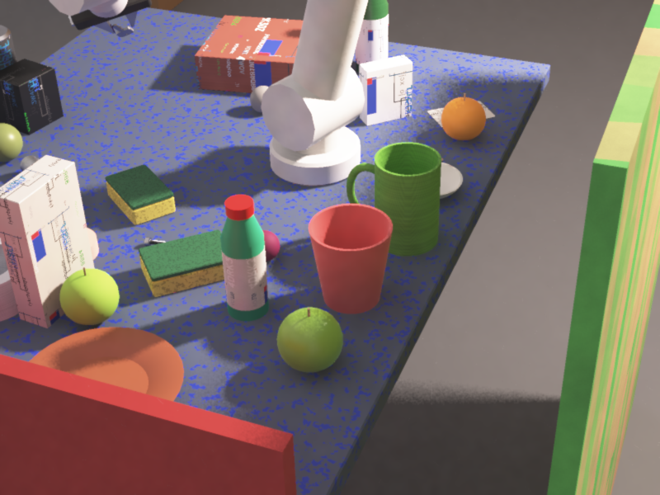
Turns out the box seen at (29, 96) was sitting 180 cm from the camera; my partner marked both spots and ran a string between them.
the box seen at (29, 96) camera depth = 180 cm.
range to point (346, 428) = 124 cm.
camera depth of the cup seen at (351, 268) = 135 cm.
